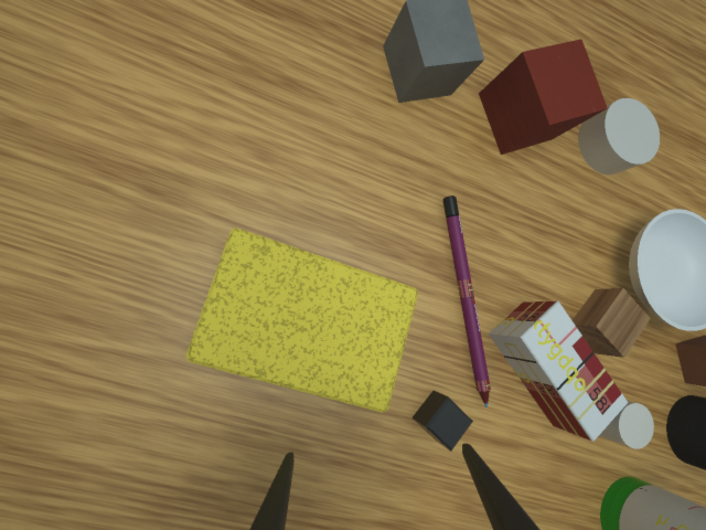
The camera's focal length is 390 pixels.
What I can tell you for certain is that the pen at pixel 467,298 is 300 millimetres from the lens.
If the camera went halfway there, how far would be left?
That comes to 150 millimetres.
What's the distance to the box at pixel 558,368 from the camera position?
278 millimetres.
